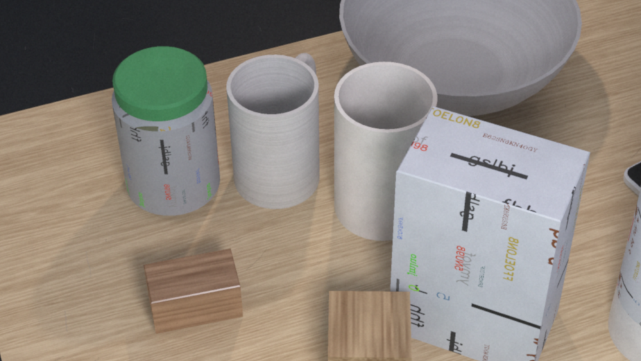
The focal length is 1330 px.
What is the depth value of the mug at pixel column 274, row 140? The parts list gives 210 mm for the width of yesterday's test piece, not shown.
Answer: 953 mm.
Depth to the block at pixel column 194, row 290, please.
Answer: 907 mm.
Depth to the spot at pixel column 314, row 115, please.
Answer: 960 mm.
